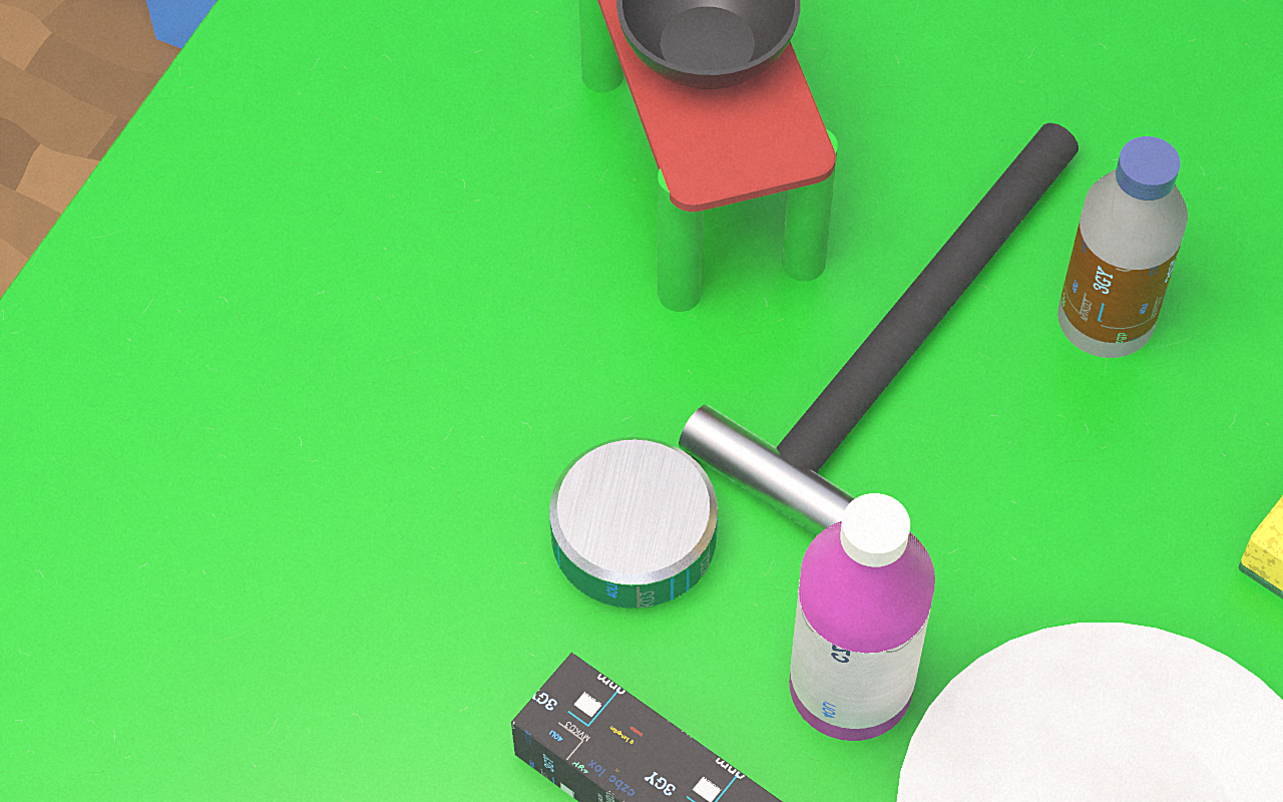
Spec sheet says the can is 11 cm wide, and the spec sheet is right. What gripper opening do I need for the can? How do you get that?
Actual span ≈ 11.0 cm (your figure)
No estimate is needed, so the answer is 11.0 cm.
